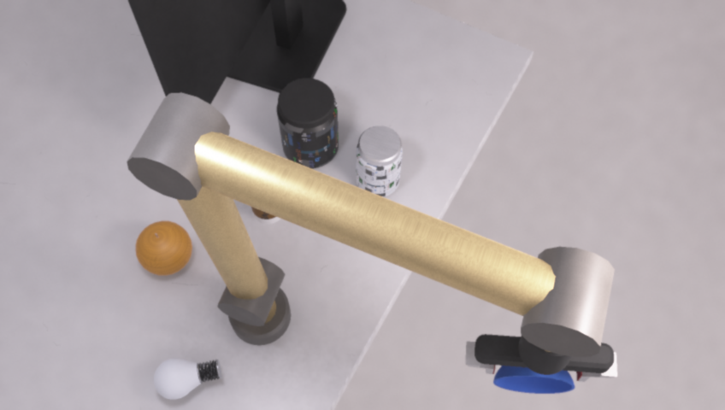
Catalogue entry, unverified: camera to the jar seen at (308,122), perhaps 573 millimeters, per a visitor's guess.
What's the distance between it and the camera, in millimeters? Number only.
949

